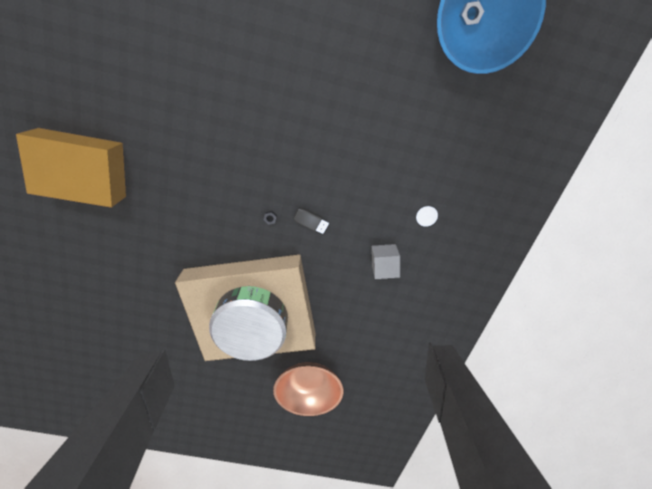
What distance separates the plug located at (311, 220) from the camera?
41.6 cm.
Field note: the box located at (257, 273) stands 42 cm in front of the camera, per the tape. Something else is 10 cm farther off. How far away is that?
52 cm.
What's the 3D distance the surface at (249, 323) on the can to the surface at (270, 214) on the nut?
12.1 cm.
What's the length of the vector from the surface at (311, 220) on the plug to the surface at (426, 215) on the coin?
12.9 cm.
